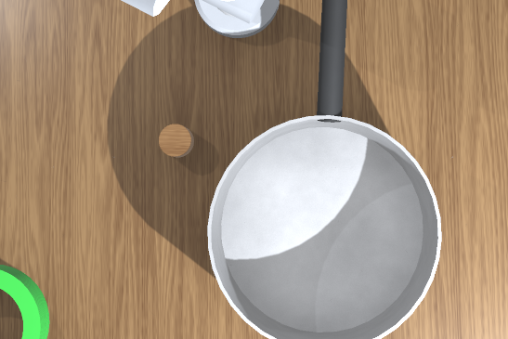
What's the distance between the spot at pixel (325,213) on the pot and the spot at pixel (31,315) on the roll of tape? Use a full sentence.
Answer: A string stretched from the spot at pixel (325,213) on the pot to the spot at pixel (31,315) on the roll of tape would measure 0.28 m.
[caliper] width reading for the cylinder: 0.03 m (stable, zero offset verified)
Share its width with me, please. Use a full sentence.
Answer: The physical width of the cylinder comes out to 0.03 m.
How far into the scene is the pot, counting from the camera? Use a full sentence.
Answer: Seen from the camera, the pot lies at a depth of 1.28 m.
